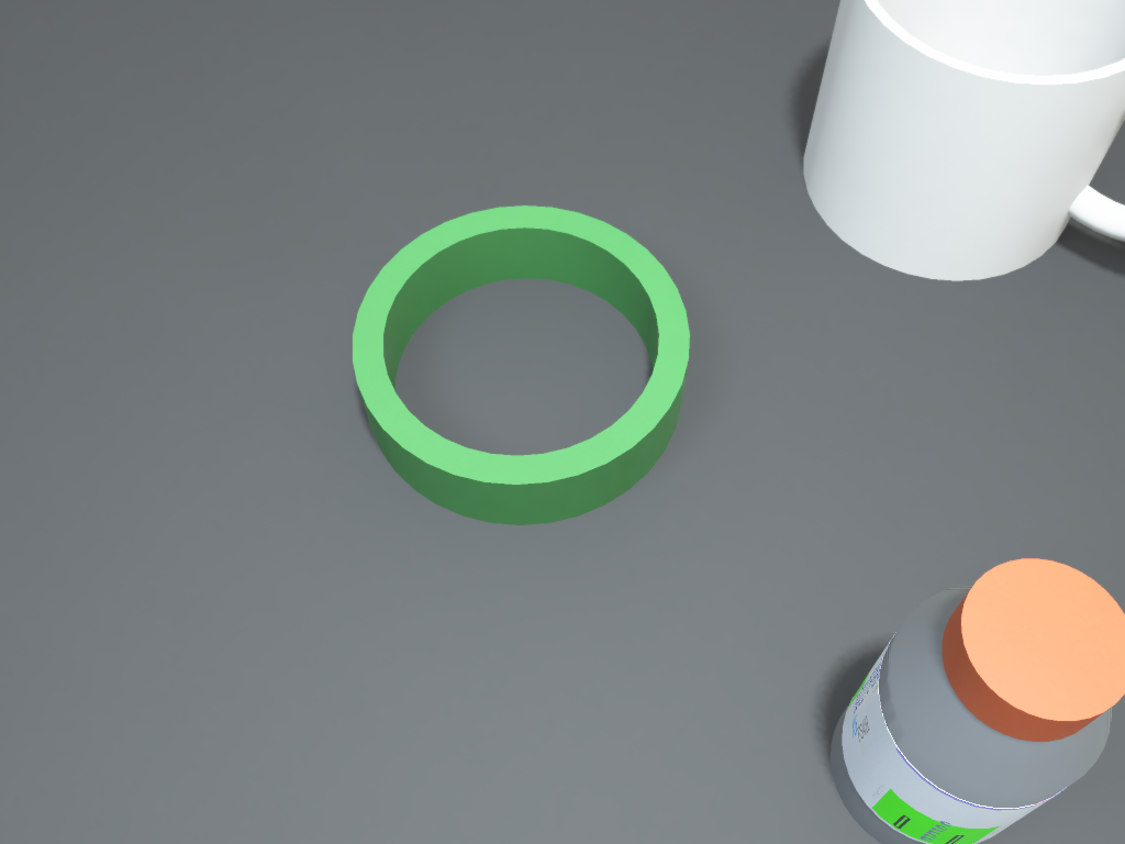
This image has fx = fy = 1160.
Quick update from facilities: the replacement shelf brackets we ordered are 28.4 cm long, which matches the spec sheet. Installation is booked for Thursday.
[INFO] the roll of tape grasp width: 9 cm
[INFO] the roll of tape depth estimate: 35 cm
